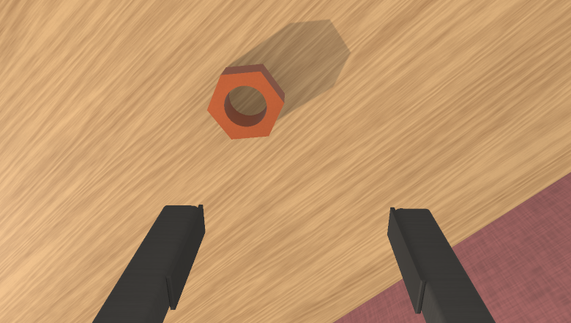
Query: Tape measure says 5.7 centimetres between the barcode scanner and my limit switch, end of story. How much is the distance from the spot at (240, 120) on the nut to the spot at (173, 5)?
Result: 6.2 centimetres
